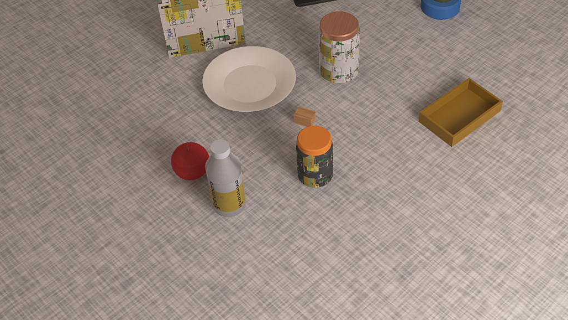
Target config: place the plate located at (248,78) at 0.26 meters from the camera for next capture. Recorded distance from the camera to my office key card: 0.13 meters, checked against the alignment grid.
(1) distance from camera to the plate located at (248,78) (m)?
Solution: ~1.55 meters.
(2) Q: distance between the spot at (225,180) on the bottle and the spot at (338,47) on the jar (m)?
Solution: ~0.37 meters.
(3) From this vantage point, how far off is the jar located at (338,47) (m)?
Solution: ~1.46 meters.
